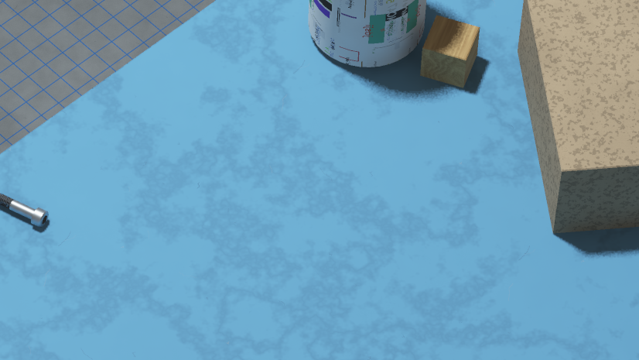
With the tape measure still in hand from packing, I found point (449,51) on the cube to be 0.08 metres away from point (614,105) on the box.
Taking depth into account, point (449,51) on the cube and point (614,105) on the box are 0.08 metres apart.
